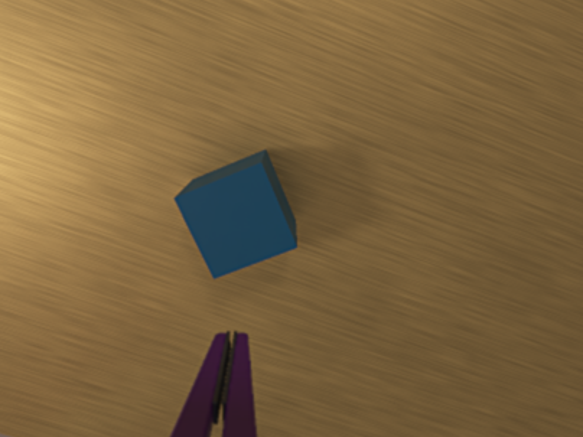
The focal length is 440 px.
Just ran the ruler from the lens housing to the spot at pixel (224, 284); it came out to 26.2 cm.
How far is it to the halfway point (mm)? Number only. 131
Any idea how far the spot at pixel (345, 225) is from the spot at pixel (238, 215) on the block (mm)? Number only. 74
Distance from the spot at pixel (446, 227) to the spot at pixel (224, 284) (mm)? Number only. 134
